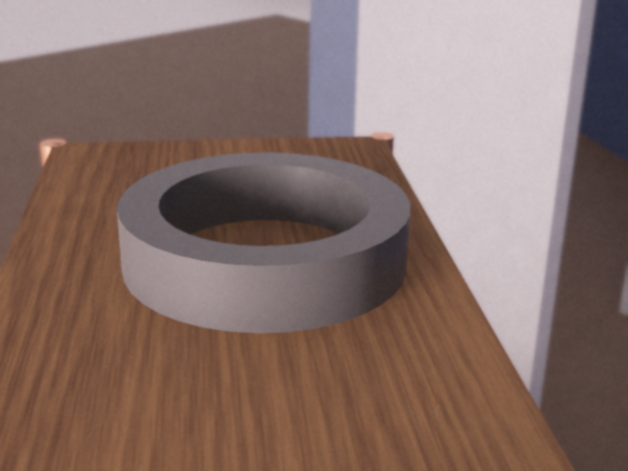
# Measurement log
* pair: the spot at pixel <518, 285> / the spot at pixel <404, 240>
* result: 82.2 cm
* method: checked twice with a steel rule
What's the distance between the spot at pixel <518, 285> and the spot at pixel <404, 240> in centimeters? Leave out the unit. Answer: 82.2
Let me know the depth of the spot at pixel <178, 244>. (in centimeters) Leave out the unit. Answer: 22.6
